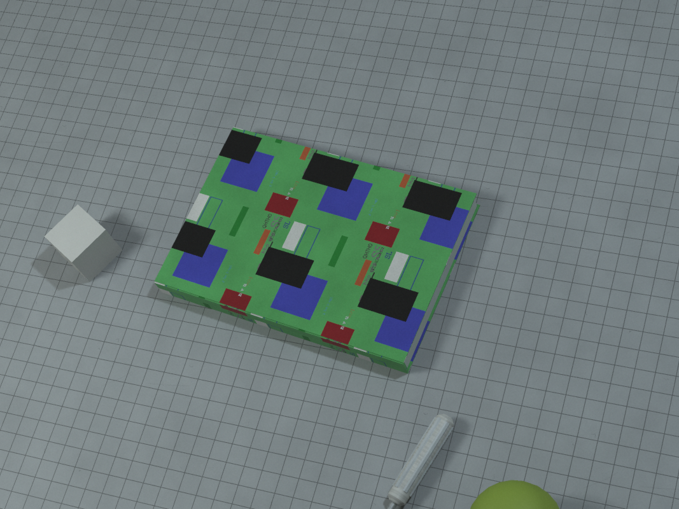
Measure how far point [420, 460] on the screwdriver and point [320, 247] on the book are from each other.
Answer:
Straight line: 0.195 m.
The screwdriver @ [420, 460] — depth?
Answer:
Roughly 1.005 m from the viewpoint.
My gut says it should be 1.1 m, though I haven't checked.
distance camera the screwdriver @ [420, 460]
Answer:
It's 1.005 m away.
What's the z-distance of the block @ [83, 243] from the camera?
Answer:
Close to 1.129 m.
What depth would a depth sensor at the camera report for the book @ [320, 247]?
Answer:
Roughly 1.097 m.
